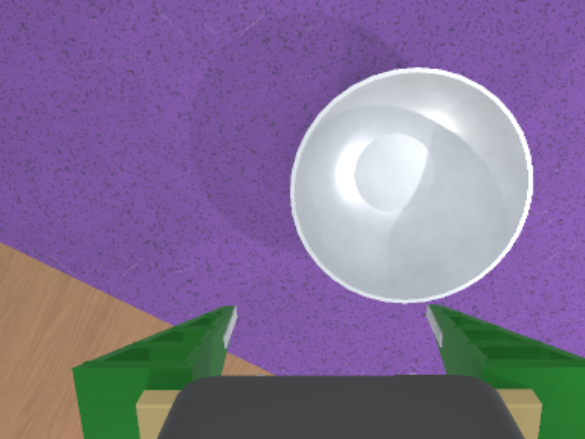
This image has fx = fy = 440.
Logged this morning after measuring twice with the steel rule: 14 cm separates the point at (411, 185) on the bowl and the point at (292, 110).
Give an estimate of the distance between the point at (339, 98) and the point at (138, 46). 20.8 cm.
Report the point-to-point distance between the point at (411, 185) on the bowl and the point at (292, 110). 14 cm.
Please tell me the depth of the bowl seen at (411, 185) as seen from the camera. 43.9 cm.
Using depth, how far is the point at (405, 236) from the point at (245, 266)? 17.1 cm.
